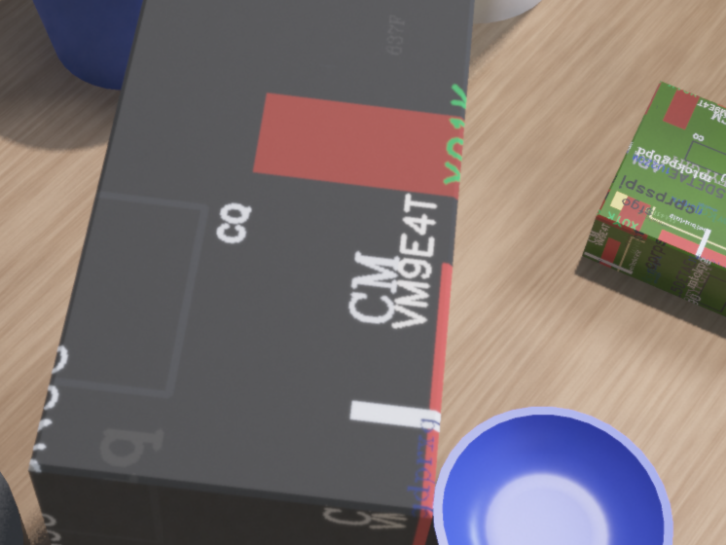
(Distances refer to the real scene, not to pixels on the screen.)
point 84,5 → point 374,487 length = 38 cm
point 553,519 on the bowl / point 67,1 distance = 25.7 cm
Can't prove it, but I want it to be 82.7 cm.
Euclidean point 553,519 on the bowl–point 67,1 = 25.7 cm
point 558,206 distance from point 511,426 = 10.9 cm
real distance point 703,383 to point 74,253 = 24.1 cm
